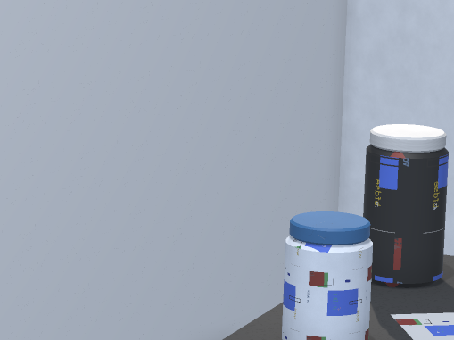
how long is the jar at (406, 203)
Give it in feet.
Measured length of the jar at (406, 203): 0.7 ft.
0.7
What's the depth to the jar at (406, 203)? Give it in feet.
9.4
